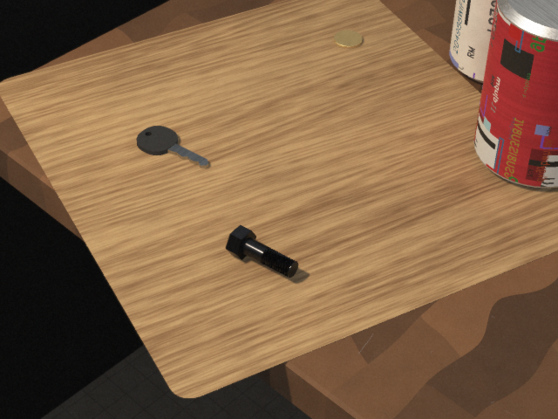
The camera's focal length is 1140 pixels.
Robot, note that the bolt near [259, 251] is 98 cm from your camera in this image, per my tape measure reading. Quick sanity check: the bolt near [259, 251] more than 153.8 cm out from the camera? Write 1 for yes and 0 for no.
0
